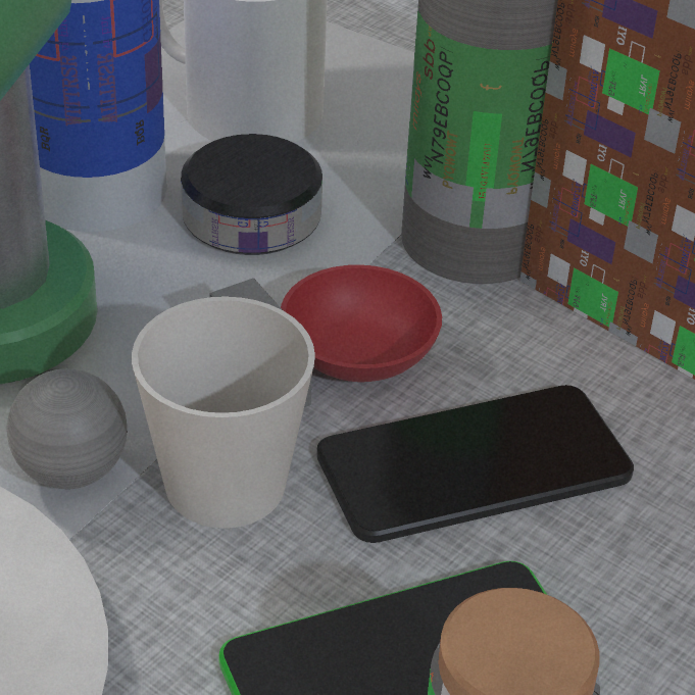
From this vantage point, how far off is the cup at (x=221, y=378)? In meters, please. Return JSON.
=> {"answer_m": 0.82}
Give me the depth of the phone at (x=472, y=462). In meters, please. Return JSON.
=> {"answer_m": 0.82}
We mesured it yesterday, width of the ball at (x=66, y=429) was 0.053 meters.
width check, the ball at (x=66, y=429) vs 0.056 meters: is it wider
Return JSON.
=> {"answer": false}
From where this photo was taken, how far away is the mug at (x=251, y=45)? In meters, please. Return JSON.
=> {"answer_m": 0.916}
